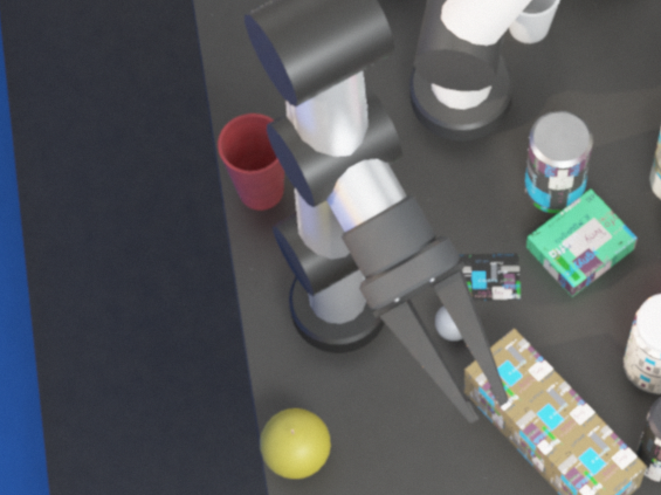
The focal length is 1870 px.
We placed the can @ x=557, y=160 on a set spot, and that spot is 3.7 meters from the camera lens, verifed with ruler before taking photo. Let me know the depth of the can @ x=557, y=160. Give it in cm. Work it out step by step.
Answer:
Distance ≈ 370.0 cm (given)
Answer: 370.0 cm
